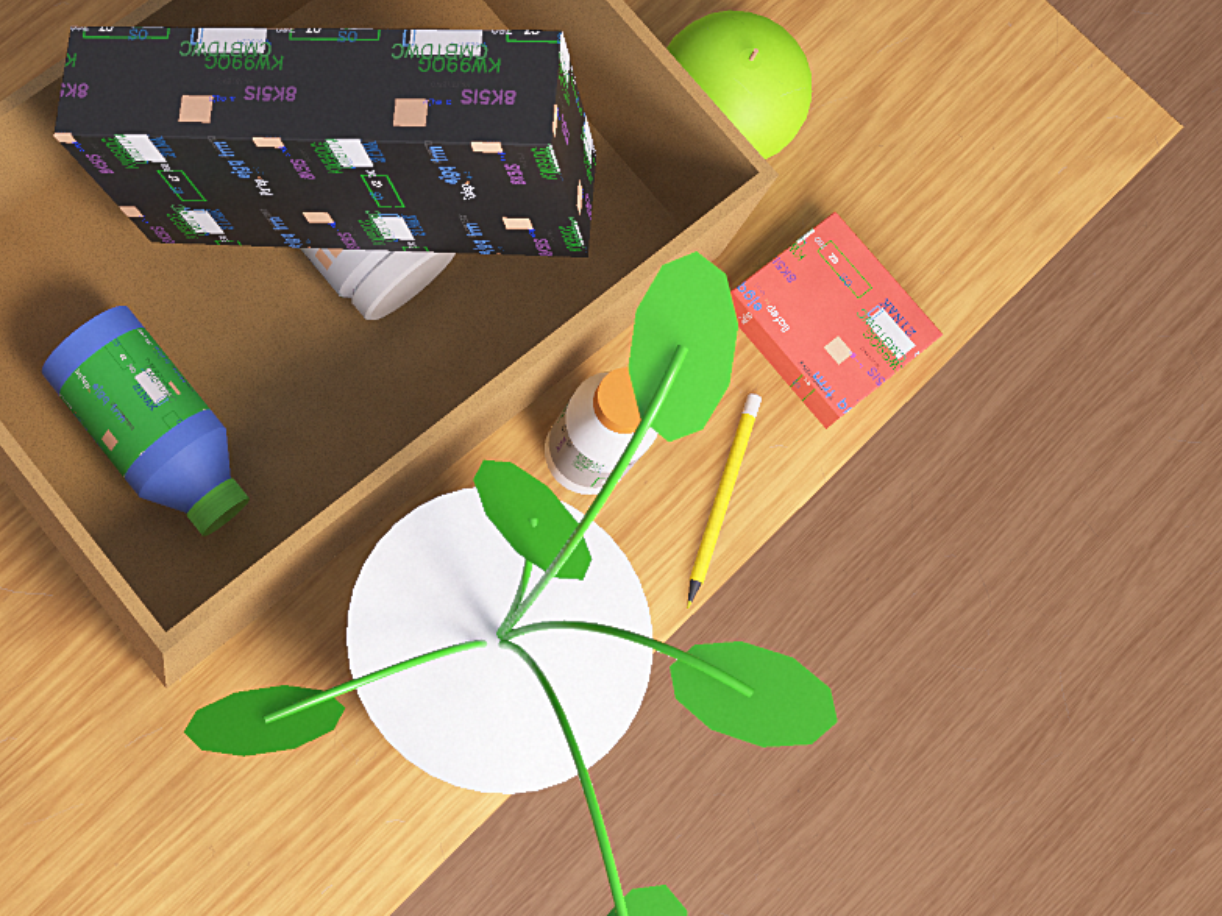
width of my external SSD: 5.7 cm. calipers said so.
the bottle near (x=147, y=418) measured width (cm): 5.4
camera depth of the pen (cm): 108.1
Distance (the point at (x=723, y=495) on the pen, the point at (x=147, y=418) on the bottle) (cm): 30.6
